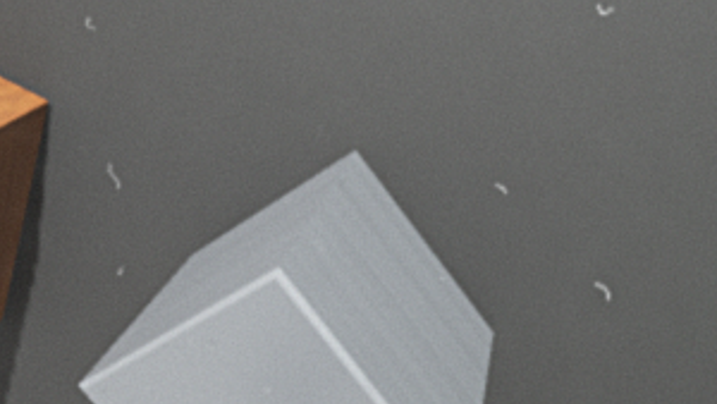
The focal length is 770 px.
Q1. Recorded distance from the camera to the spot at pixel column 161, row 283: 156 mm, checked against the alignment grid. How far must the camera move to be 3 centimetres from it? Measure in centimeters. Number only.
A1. 12.6

